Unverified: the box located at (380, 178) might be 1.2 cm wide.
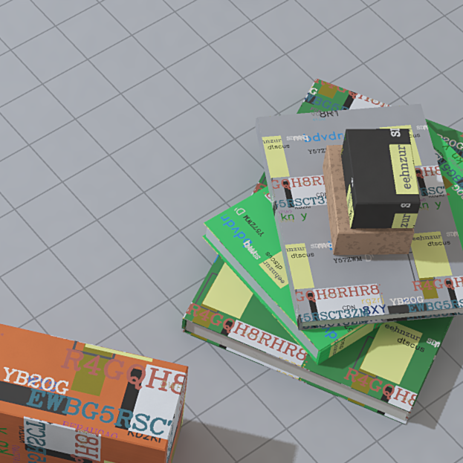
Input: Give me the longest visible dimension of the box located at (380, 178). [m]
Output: 0.067
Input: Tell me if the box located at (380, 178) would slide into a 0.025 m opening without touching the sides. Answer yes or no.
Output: no
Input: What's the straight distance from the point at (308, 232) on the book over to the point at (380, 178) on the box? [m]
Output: 0.068
